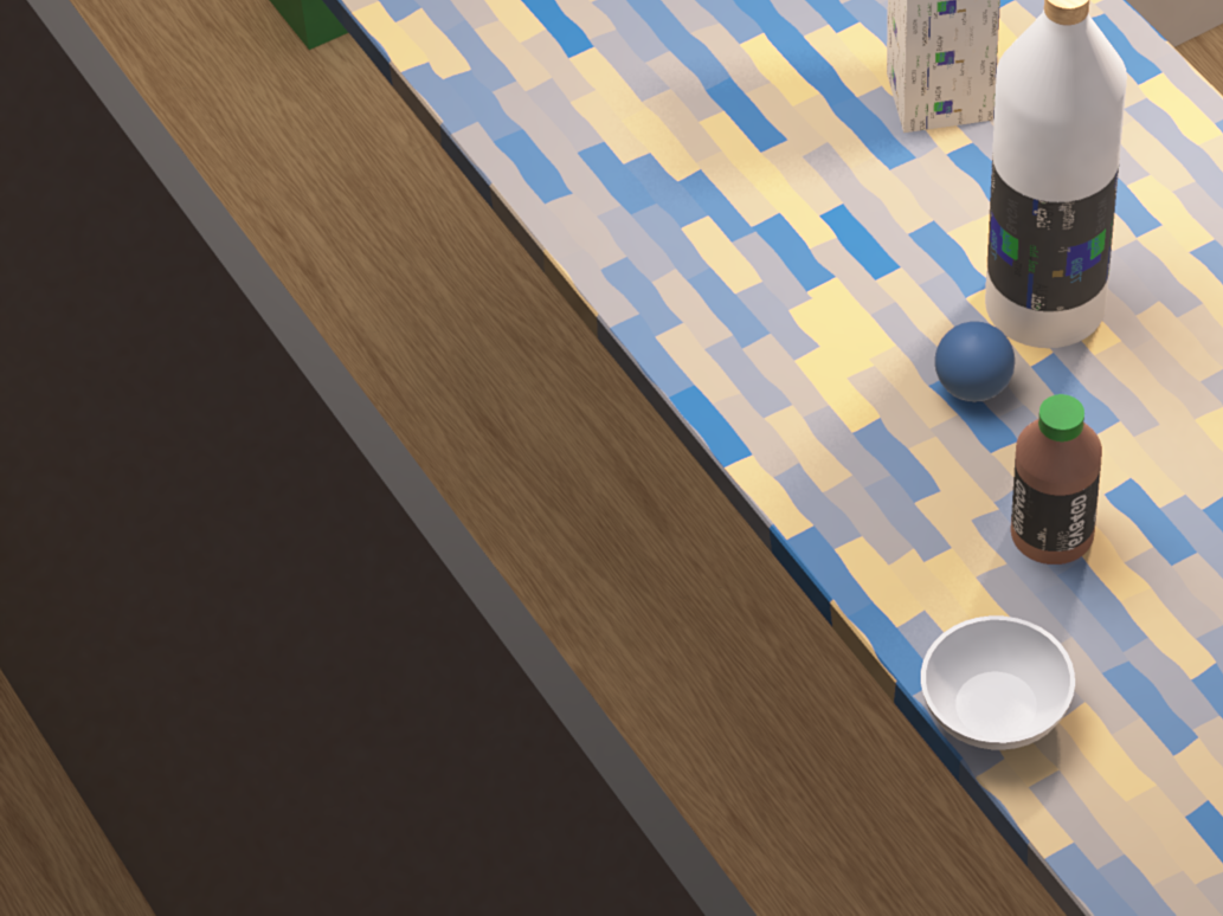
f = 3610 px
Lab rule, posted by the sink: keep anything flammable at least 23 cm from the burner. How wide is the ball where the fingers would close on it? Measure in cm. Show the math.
Depth ~ 252.3 cm
Endpoints: (934, 360), (1014, 360)
Apparent size = 1014 - 934 = 80 px
Actual size = depth * apparent size / focal length = 252.3 * 80 / 3610 = 5.6 cm
